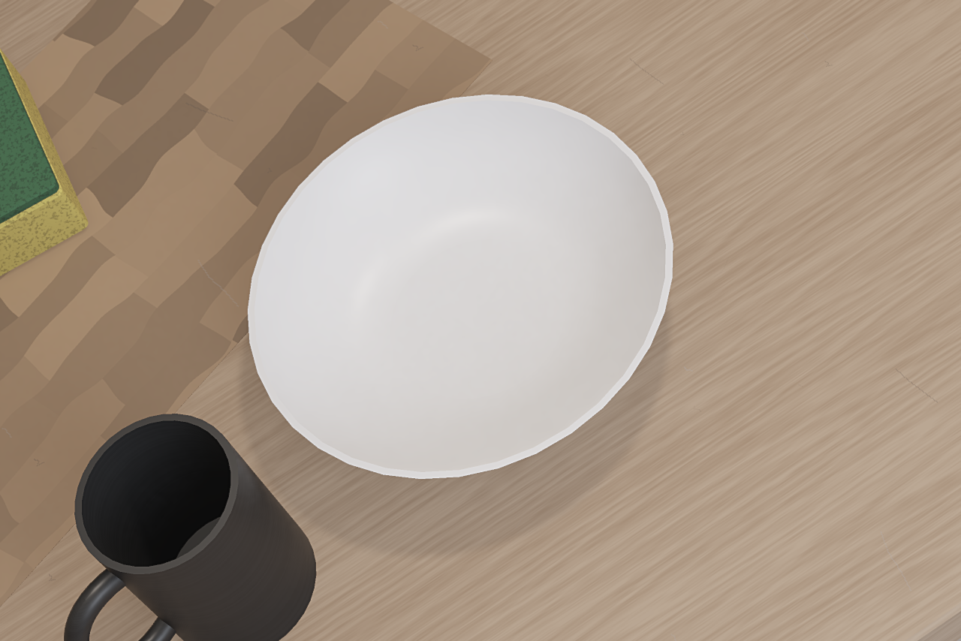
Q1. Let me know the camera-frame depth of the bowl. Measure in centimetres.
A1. approx. 93.2 centimetres

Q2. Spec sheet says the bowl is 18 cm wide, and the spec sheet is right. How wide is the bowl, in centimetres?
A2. 18 centimetres

